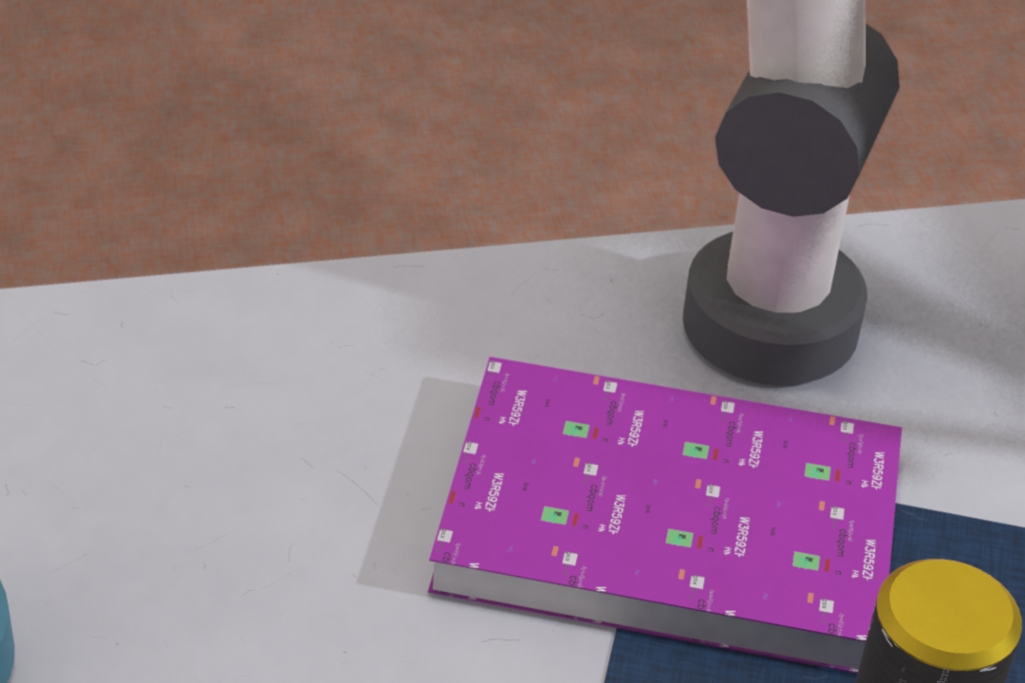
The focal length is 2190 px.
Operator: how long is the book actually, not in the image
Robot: 19.8 cm
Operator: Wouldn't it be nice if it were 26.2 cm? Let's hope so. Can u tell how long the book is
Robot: 19.8 cm
